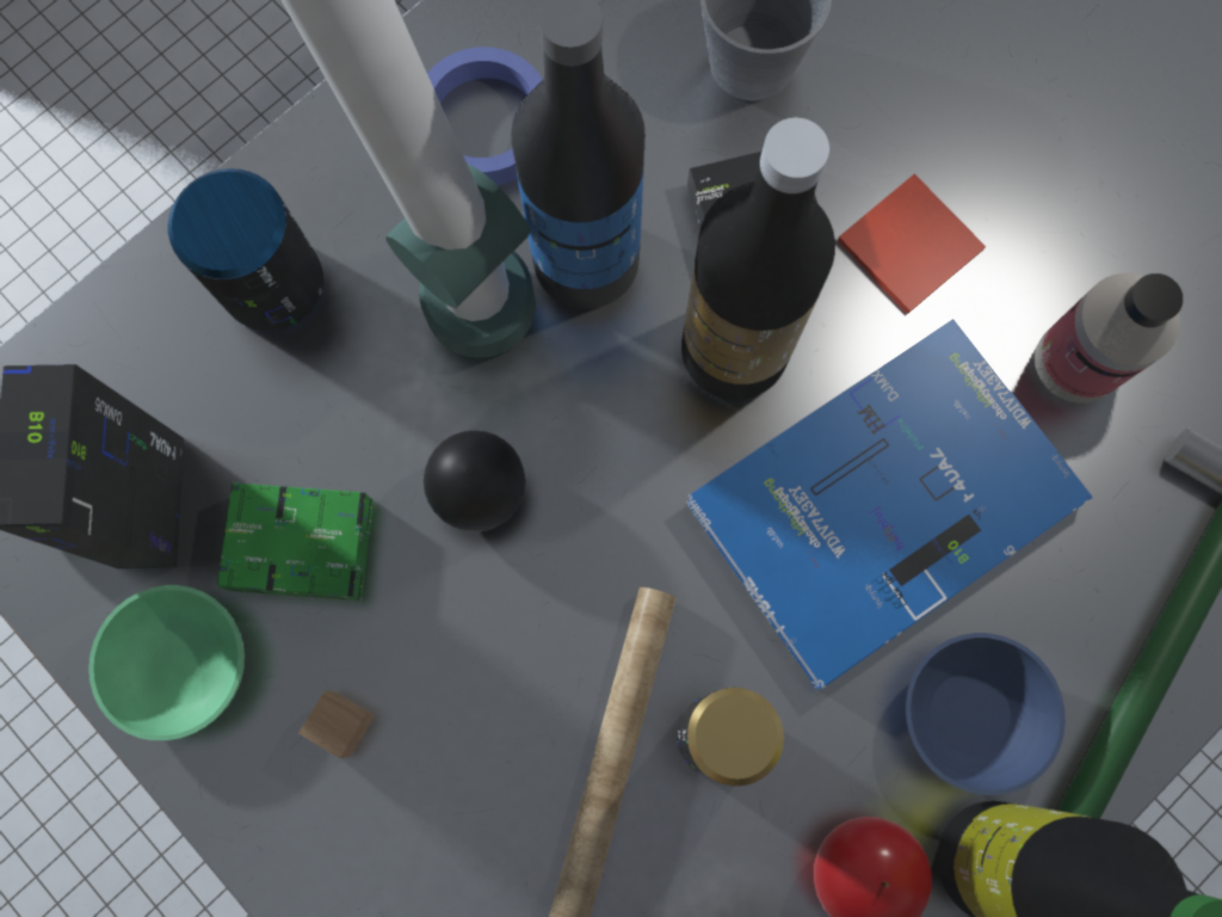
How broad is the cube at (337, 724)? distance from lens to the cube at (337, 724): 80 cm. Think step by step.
Depth = 80.0 cm (given)
Edges: (313, 710), (360, 738)
Size in pixels = sqrt((360 - 313)^2 + (738 - 710)^2) = 55 px
Focal length ≈ 1230 px
Actual size = depth * size in pixels / focal length = 80.0 * 55 / 1230 = 3.6 cm
